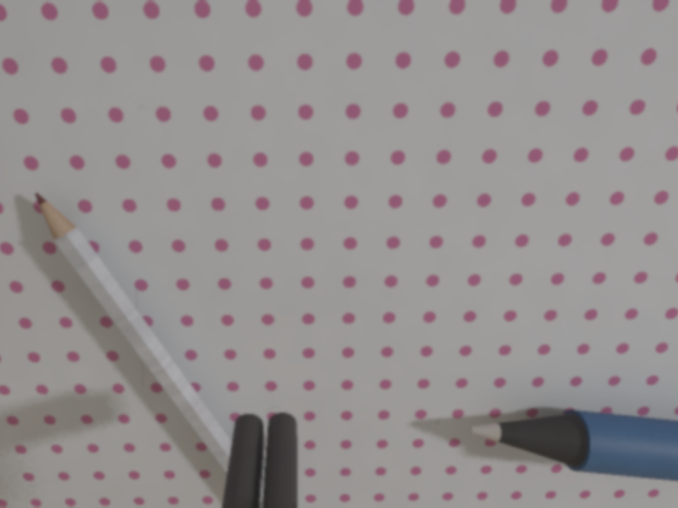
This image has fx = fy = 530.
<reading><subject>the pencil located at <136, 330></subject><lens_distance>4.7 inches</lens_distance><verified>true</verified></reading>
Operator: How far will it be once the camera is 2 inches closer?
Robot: 2.7 inches
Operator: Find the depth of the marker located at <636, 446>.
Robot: 5.2 inches
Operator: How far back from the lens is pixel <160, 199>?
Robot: 4.5 inches
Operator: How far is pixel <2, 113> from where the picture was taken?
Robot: 4.1 inches
